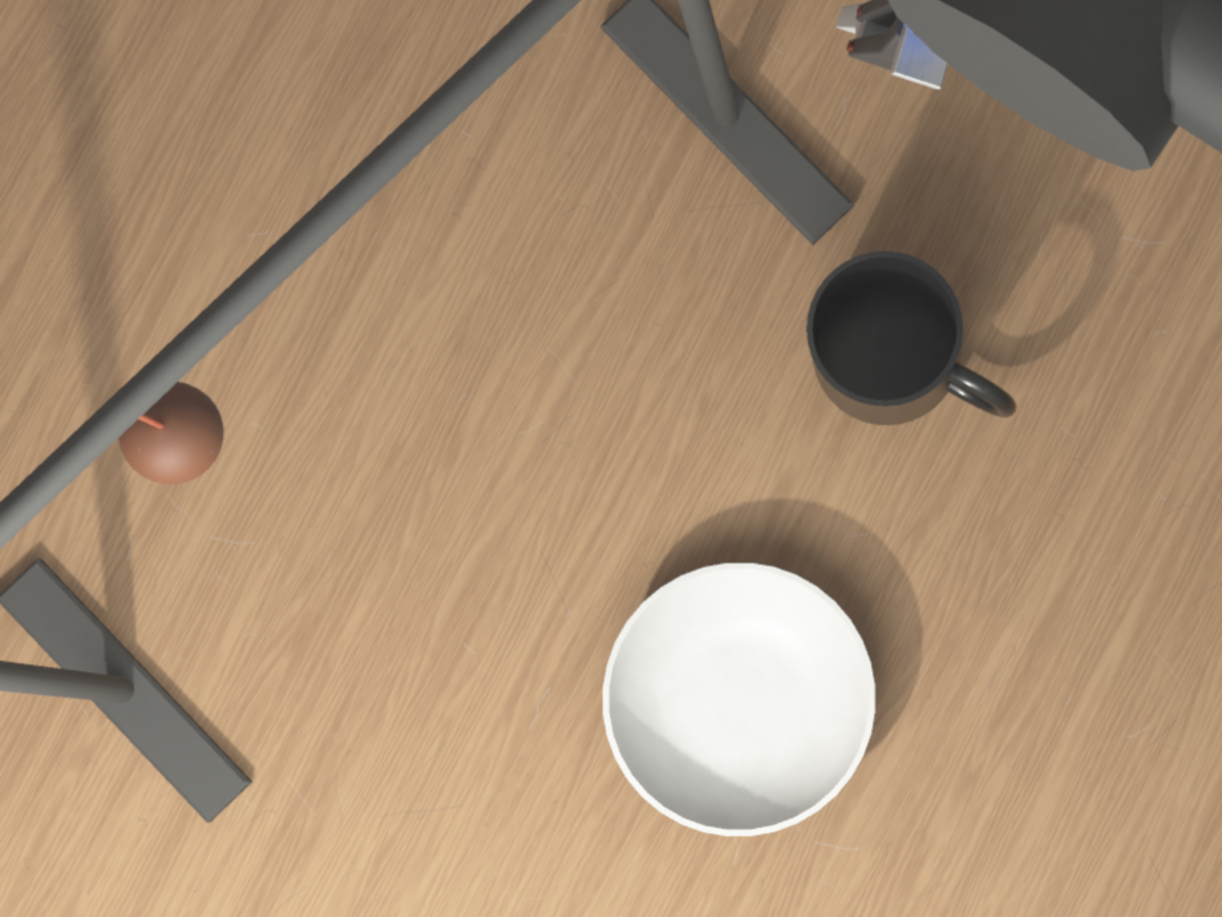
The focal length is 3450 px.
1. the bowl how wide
0.14 meters.
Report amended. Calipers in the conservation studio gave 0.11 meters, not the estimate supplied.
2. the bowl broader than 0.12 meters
Nope.
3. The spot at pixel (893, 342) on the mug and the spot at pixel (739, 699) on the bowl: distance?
0.16 meters.
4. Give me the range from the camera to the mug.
1.44 meters.
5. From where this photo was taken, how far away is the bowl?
1.42 meters.
